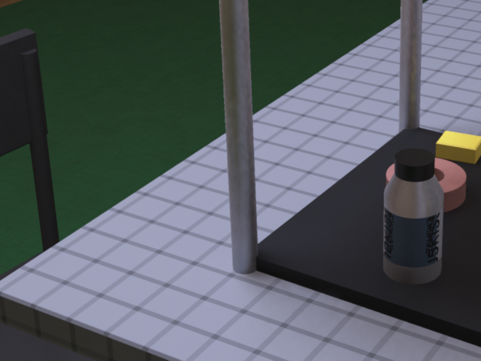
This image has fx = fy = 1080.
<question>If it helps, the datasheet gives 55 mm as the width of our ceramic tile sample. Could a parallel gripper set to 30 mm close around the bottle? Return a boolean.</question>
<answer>false</answer>
